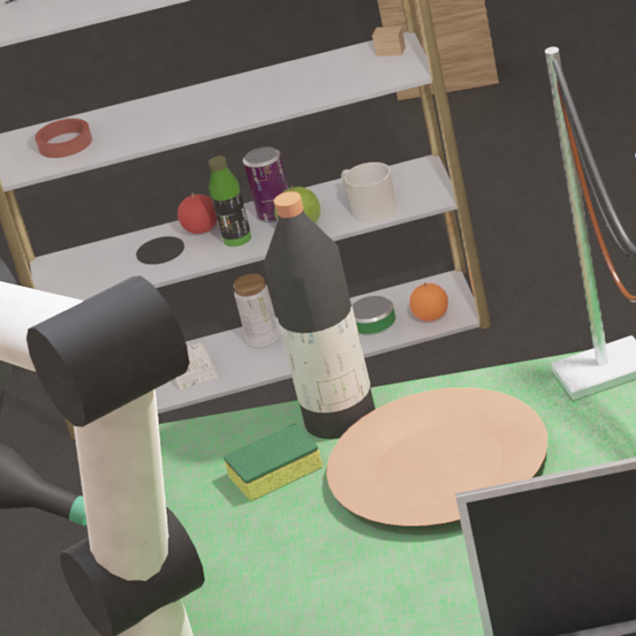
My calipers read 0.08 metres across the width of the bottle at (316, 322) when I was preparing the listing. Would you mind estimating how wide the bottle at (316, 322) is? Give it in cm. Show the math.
Physical span = 8.0 cm (from the question)
There's nothing to calculate: the width is 8.0 cm.
